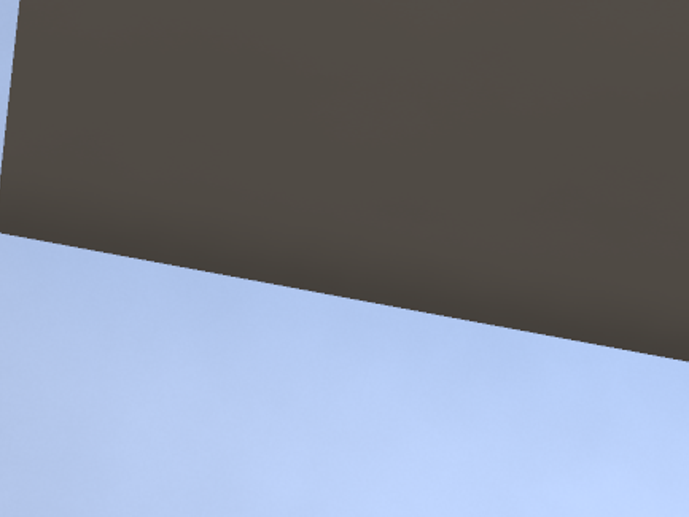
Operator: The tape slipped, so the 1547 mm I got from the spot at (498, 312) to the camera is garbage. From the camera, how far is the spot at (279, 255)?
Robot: 484 mm
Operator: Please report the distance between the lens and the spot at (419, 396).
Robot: 495 mm
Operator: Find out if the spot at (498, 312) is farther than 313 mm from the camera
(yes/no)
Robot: yes
